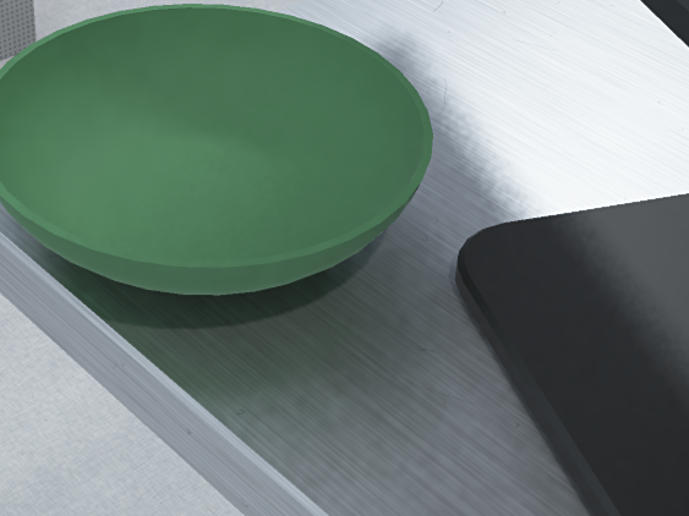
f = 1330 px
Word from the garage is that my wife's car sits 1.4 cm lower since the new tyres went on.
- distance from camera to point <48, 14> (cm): 202.3
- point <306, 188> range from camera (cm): 47.8
